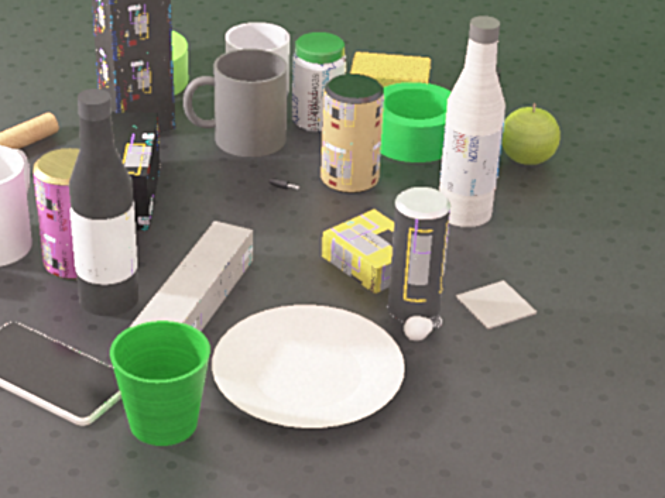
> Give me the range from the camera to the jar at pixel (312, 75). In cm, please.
About 166 cm from the camera.
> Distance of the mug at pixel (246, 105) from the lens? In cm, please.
Maybe 162 cm.
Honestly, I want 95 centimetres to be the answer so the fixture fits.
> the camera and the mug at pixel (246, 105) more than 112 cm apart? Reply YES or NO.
YES
